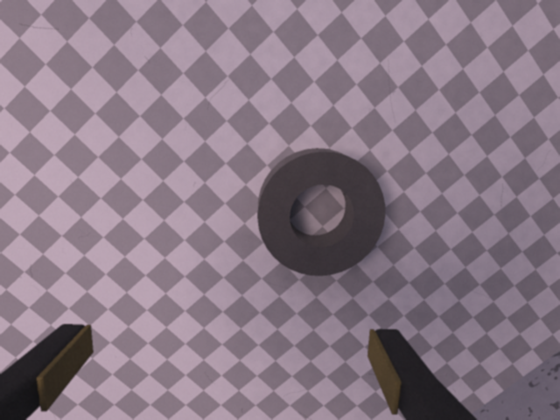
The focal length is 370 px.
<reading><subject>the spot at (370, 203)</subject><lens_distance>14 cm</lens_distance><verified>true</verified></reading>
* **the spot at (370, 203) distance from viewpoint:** 14 cm
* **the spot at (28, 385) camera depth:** 6.3 cm
